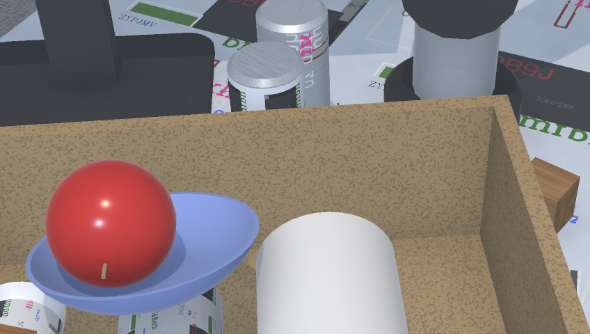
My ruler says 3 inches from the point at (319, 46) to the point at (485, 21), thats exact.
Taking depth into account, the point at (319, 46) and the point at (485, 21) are 3 inches apart.
